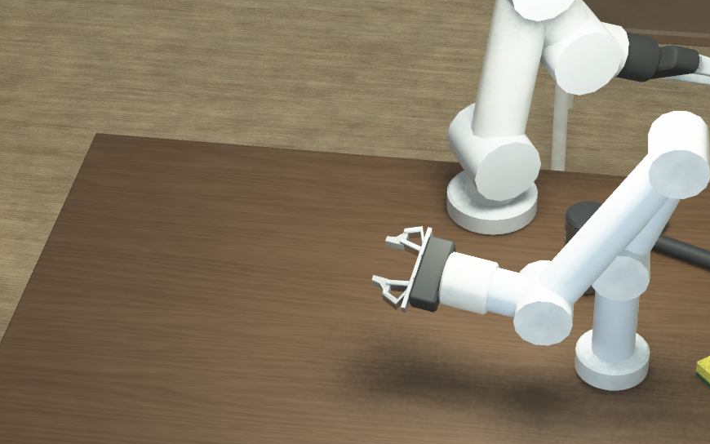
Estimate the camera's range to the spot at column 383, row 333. approx. 2.69 meters
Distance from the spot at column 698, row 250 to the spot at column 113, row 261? approx. 0.84 meters
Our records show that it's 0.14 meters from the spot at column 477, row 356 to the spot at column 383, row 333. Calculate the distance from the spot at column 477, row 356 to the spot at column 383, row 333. 0.14 meters
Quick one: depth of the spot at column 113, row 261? approx. 2.9 meters
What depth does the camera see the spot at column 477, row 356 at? approx. 2.72 meters
